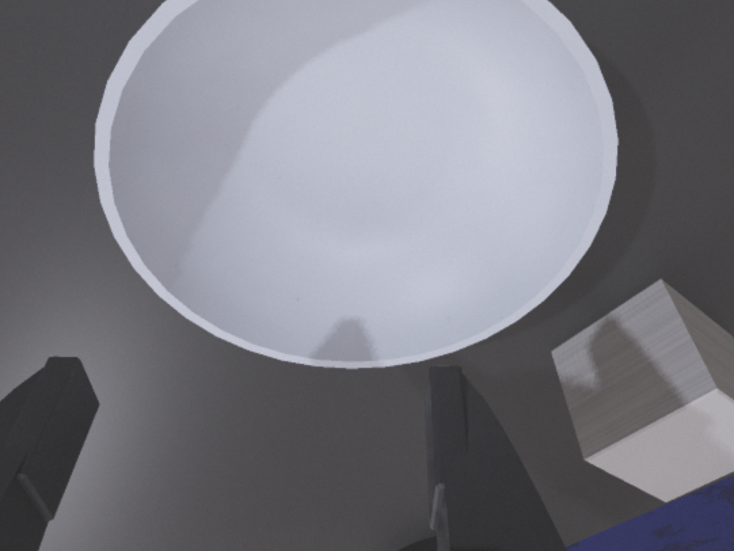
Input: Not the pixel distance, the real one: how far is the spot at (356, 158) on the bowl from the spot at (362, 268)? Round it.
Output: It comes to 4 centimetres.
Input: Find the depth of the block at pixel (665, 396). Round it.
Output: Somewhere near 19 centimetres.
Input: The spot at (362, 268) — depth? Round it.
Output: Estimated at 20 centimetres.
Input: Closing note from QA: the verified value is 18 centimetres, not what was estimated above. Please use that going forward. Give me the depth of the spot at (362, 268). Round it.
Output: That's given as 18 centimetres.
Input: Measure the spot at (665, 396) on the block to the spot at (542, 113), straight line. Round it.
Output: It comes to 9 centimetres.
